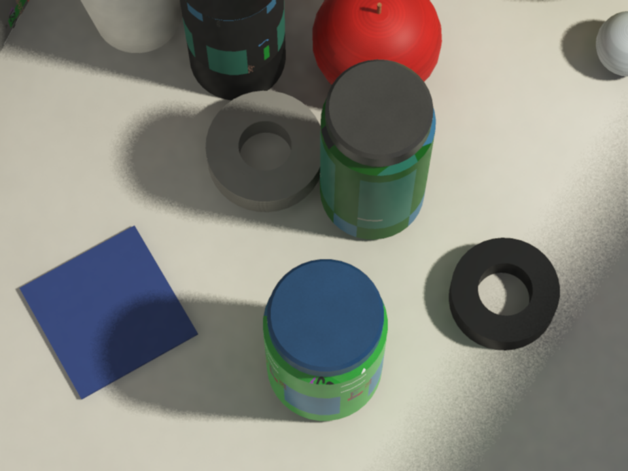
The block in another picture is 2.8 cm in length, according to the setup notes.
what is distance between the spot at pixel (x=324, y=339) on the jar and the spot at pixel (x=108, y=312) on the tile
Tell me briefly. 17.4 cm
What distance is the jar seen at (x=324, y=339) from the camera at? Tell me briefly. I'd estimate 95.5 cm.
